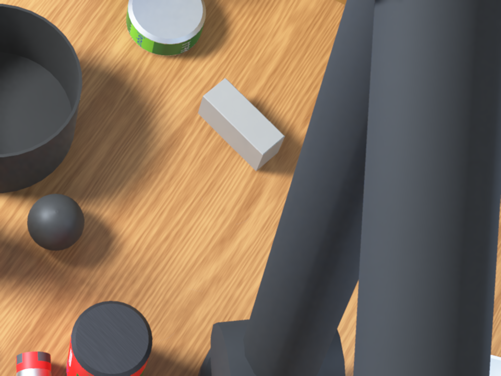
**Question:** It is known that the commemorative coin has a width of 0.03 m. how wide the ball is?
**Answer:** about 0.056 m

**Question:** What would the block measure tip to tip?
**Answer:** about 0.097 m

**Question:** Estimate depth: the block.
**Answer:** about 1.364 m

